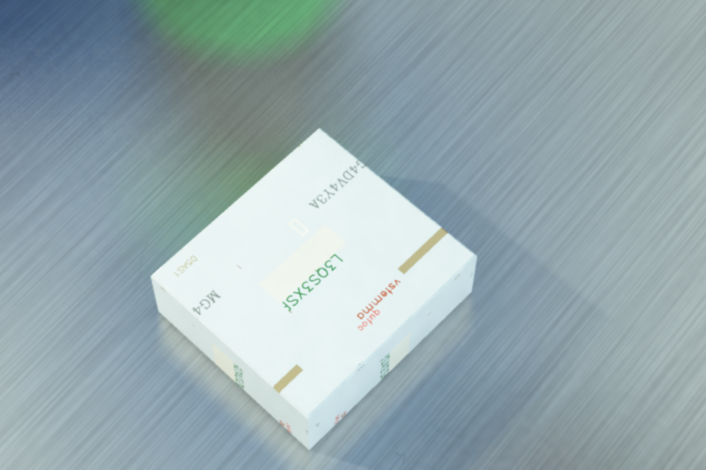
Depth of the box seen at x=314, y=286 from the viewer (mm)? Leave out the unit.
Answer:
534
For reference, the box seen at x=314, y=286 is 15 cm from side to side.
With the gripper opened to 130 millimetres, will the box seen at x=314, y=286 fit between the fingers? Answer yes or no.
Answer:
no
